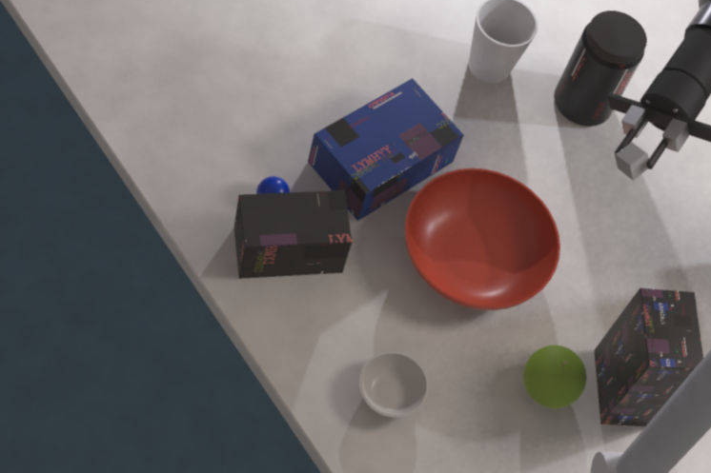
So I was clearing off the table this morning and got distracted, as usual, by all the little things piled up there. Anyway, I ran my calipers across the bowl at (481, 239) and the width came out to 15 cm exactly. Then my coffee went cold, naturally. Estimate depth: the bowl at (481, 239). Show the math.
Actual size = 15.0 cm (given)
Edges: (405, 239), (558, 239)
Size in pixels = 558 - 405 = 153 px
Focal length ≈ 1310 px
Distance from the camera = focal length × actual size / size in pixels = 1310 × 15.0 / 153 = 128.4 cm
